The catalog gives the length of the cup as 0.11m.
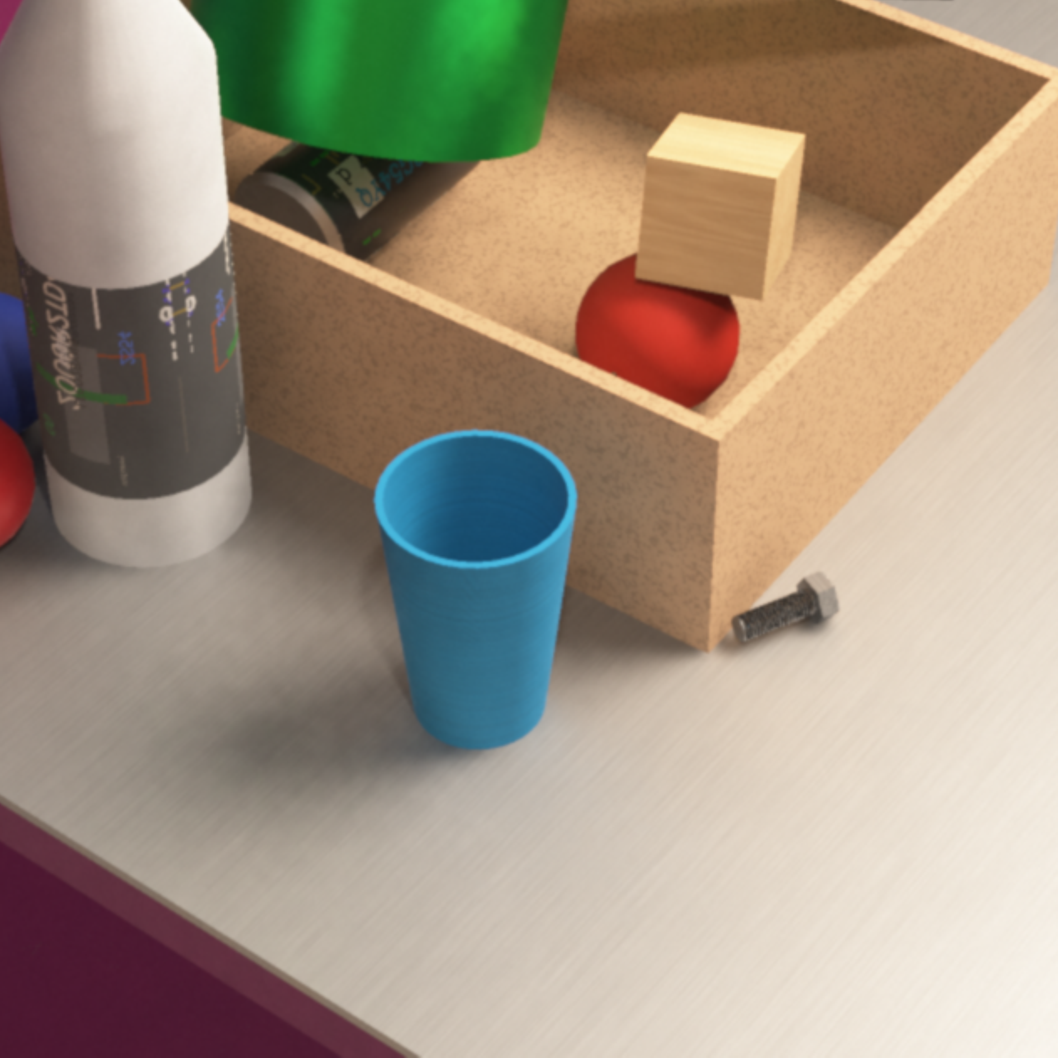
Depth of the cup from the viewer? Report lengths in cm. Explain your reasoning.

Real size = 11.0 cm (as stated)
Opposite edges: (476, 431), (476, 748)
Size in the image = 748 - 431 = 317 px
Focal length ≈ 3140 px
Depth = focal length * real size / size in the image = 3140 * 11.0 / 317 = 109.0 cm
